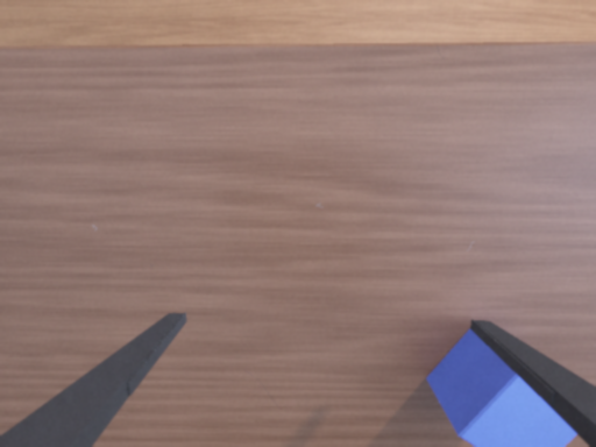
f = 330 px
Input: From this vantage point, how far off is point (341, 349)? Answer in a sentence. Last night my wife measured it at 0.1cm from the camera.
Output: It looks closer to 17.6cm, so I'd double-check that 0.1cm.
